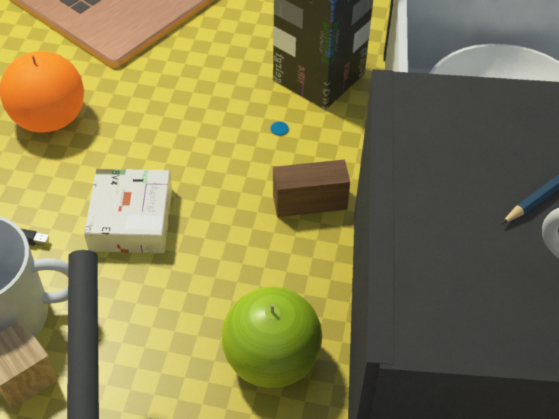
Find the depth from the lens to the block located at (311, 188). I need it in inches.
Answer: 33.6 inches
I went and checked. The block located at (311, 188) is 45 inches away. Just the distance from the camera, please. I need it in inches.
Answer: 45 inches
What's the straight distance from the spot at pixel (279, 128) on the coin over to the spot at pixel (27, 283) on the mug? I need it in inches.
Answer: 17.1 inches
